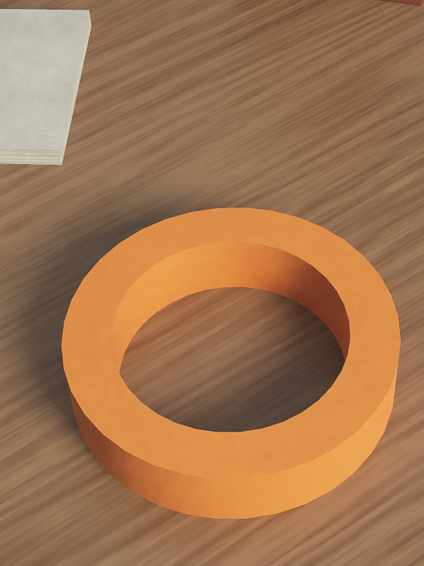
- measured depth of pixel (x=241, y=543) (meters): 0.37
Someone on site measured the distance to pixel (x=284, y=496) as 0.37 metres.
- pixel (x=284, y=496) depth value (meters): 0.37
